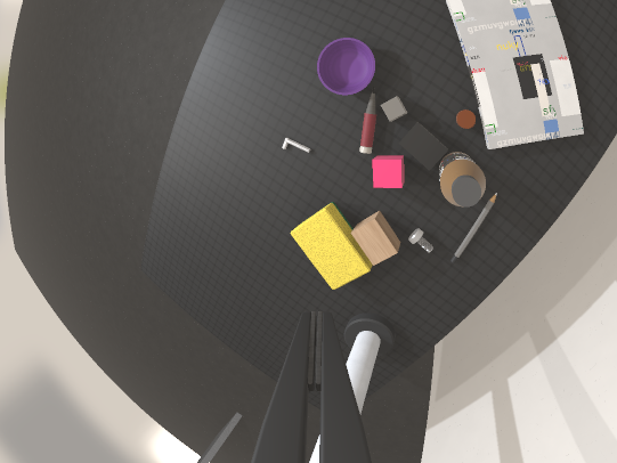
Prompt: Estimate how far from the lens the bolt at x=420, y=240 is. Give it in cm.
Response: 41.9 centimeters

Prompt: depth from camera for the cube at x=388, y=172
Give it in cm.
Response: 38.2 centimeters

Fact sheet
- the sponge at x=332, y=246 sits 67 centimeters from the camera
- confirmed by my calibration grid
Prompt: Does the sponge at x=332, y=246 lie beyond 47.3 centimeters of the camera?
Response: Yep

